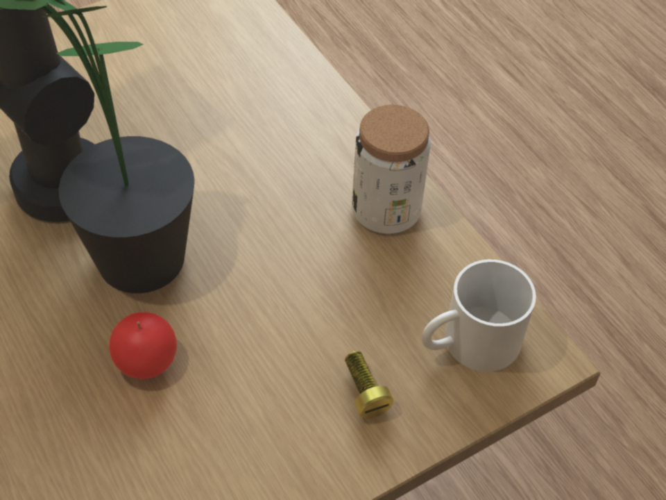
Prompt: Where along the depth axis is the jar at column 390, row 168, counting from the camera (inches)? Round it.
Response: About 44 inches

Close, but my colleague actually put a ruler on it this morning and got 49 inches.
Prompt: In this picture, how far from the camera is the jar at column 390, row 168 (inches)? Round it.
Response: 49 inches

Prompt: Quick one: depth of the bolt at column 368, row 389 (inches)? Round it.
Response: About 46 inches

